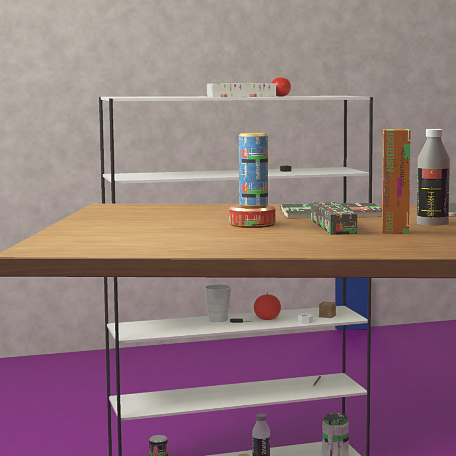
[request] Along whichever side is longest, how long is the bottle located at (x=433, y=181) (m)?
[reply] ~0.18 m
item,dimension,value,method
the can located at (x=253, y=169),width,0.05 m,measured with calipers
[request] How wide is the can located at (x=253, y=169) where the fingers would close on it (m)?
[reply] 0.05 m
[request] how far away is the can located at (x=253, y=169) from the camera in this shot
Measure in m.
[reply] ~1.78 m
